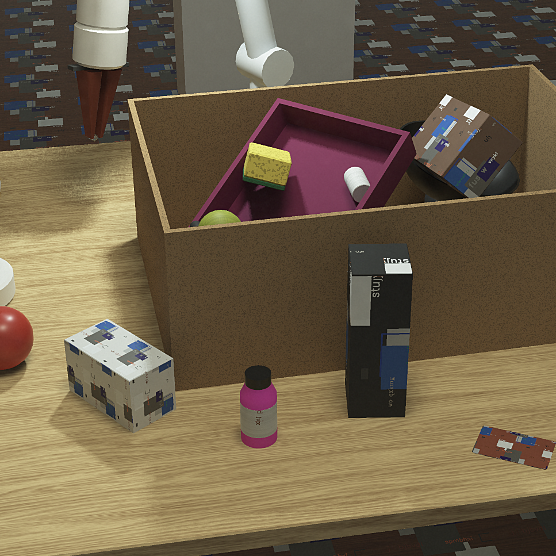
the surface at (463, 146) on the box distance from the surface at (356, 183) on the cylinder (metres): 0.15
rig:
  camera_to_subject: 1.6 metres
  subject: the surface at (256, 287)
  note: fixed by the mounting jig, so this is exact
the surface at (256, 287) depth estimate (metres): 1.6
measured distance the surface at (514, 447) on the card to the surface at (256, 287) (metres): 0.37
